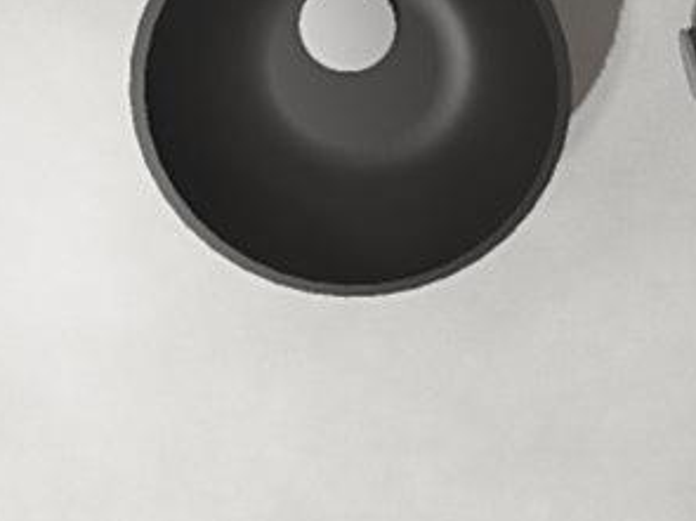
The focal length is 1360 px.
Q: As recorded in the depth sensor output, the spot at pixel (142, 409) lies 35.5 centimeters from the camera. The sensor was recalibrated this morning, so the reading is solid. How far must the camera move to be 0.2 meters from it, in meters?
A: 0.155 meters
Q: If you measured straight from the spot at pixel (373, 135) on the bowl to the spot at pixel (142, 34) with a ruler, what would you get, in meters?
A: 0.06 meters
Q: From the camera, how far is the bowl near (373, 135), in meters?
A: 0.314 meters
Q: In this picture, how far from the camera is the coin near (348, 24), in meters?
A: 0.3 meters
